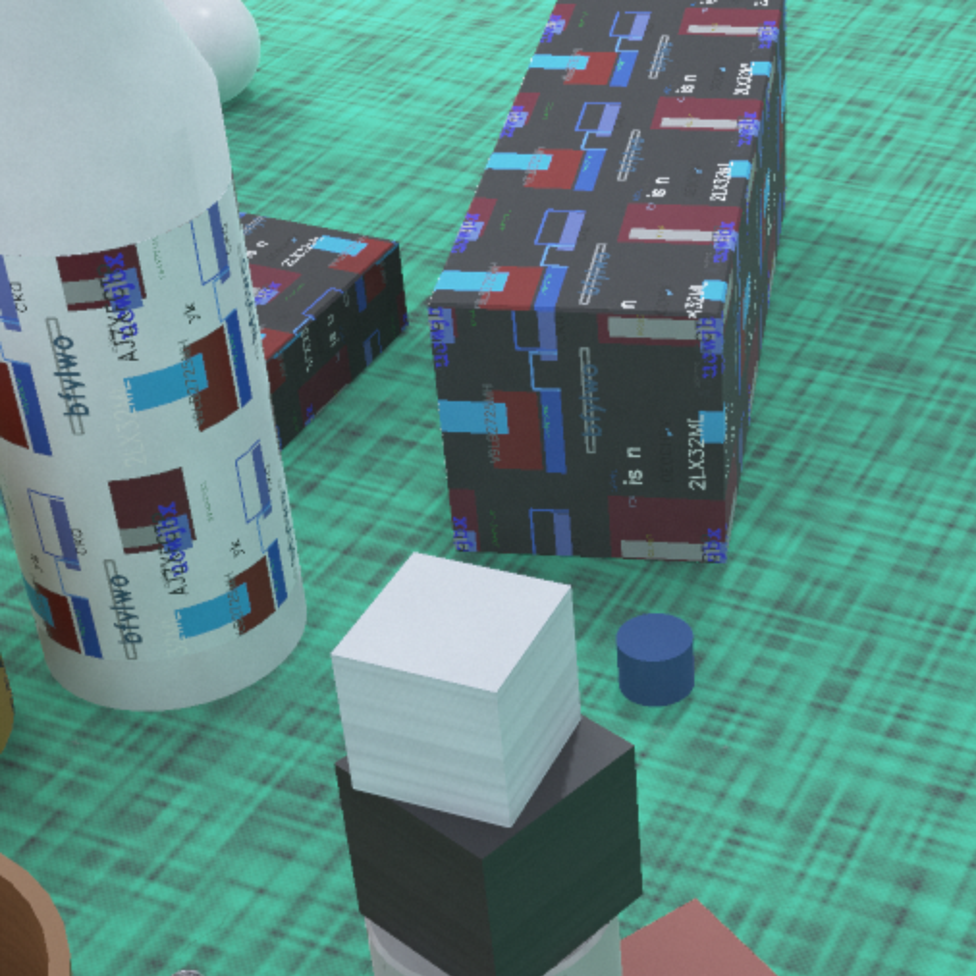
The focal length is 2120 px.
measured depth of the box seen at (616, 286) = 507 mm
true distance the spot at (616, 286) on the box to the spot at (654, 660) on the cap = 91 mm
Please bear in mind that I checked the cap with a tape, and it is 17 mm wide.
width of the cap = 17 mm
